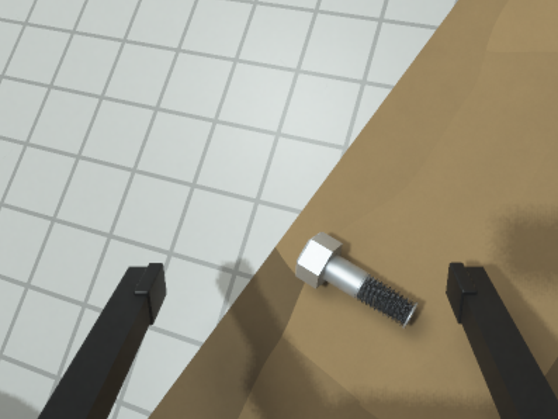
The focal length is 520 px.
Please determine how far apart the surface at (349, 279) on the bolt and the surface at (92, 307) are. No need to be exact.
5 inches.

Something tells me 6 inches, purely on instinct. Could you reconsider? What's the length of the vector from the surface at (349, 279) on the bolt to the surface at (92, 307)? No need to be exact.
5 inches.

